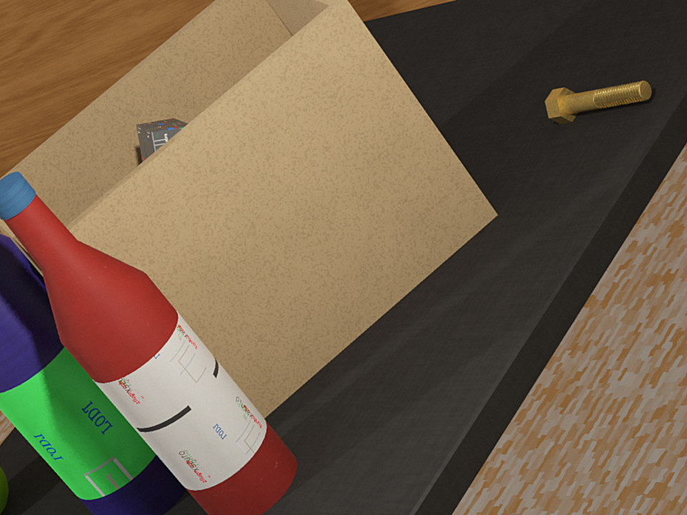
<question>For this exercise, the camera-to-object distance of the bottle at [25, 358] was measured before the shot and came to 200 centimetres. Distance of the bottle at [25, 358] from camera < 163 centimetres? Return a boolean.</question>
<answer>False</answer>
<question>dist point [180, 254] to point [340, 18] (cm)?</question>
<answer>29 centimetres</answer>
